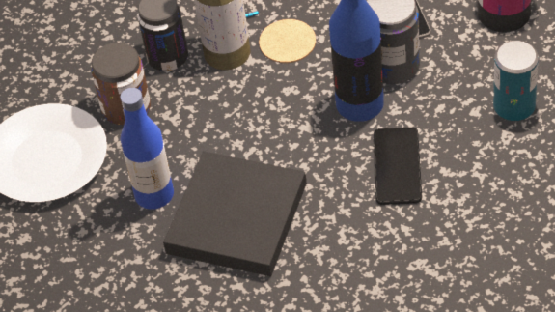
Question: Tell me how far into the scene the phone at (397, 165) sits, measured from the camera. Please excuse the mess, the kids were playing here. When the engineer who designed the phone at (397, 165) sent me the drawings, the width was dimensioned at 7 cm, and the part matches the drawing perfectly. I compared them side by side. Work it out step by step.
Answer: Actual size: about 7.0 cm (given)
Opposite edges: (374, 166), (419, 164)
Size in the image = sqrt((419 - 374)^2 + (166 - 164)^2) = 45 px
Focal length: about 1650 px
Depth = focal length * actual size / size in the image = 1650 * 7.0 / 45 = 256.7 cm
